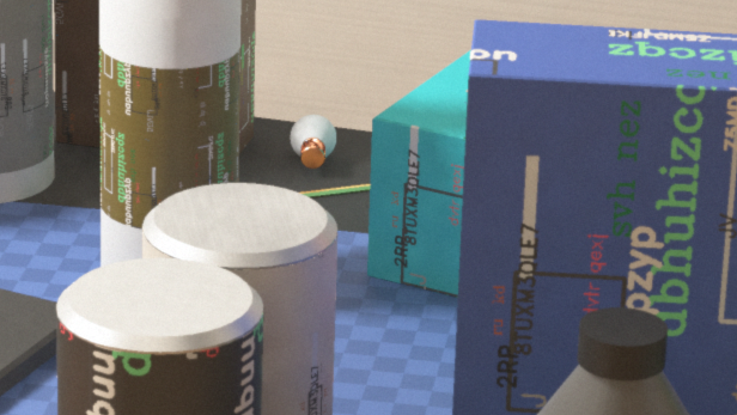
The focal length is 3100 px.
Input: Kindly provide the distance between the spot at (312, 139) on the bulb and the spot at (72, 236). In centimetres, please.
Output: 13.9 cm
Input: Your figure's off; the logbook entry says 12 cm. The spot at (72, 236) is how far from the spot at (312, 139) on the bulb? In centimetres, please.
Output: 12 cm
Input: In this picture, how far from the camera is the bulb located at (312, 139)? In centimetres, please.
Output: 129.9 cm
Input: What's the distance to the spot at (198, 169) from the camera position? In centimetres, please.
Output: 115.1 cm
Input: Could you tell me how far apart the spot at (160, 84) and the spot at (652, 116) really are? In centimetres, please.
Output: 25.1 cm
